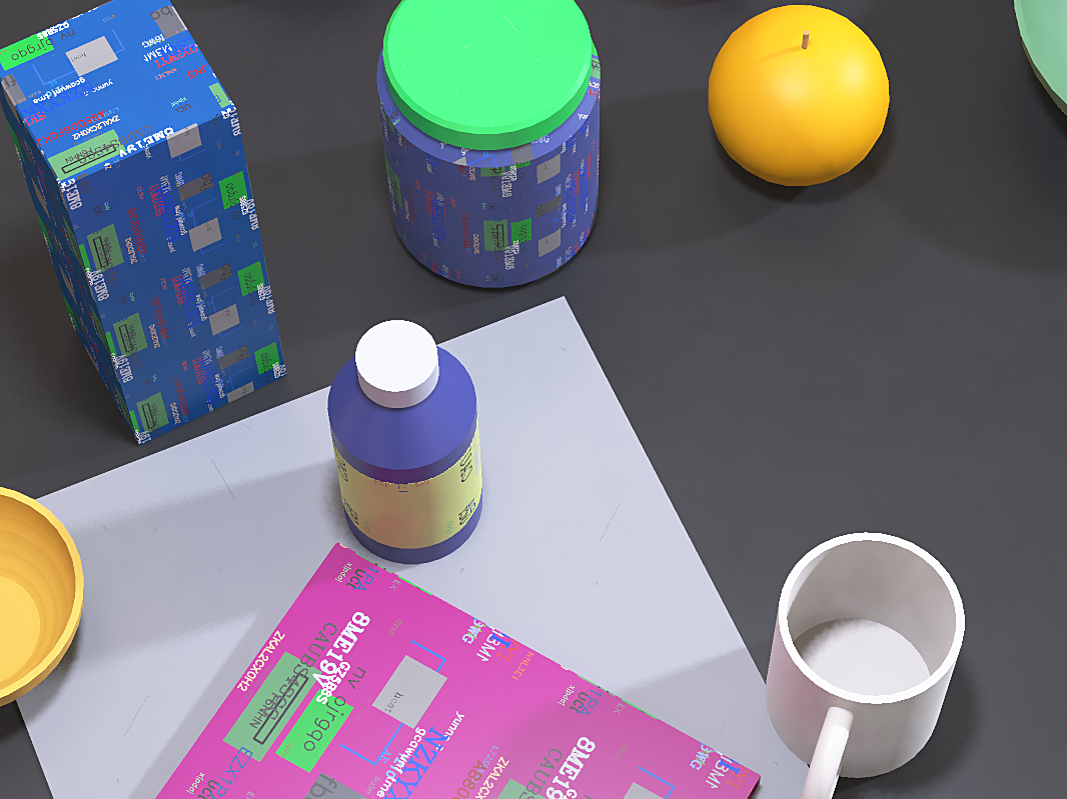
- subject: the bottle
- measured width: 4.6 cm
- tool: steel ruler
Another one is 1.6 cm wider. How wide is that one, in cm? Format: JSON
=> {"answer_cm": 6.2}
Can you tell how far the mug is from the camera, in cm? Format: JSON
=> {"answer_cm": 90.8}
